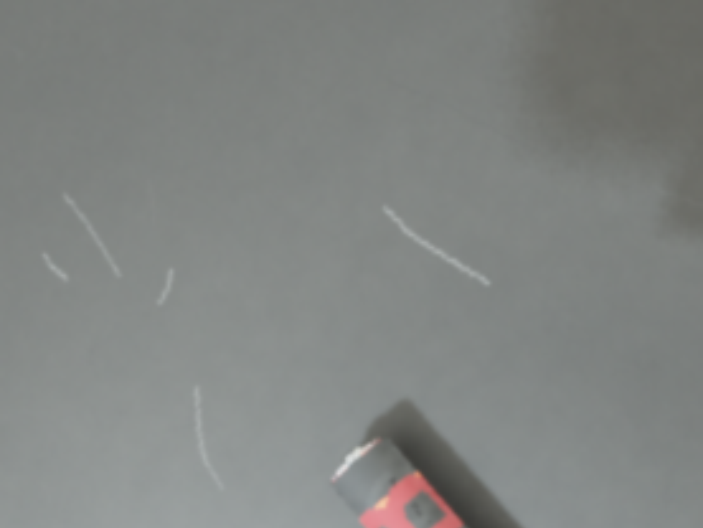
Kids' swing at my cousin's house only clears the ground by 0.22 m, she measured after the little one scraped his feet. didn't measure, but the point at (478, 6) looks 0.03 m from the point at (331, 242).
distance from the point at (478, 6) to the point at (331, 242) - 0.04 m
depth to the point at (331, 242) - 0.18 m
